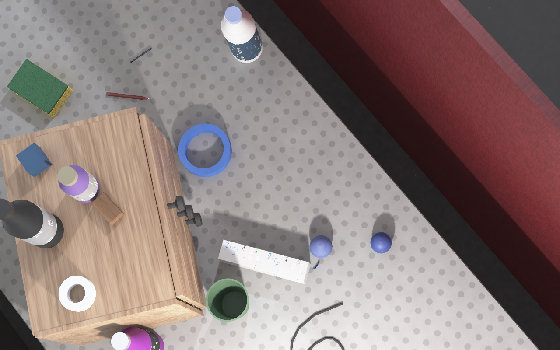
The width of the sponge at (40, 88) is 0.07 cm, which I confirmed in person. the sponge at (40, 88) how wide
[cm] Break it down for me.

0.07 cm can't be right, so I'll go by the picture.
Depth ~ 222.7 cm
Endpoints: (30, 103), (49, 73)
Size in the image = sqrt((49 - 30)**2 + (103 - 73)**2) = 36 px
Focal length ~ 1140 px
Actual size = depth * size in the image / focal length = 222.7 * 36 / 1140 = 7.0 cm
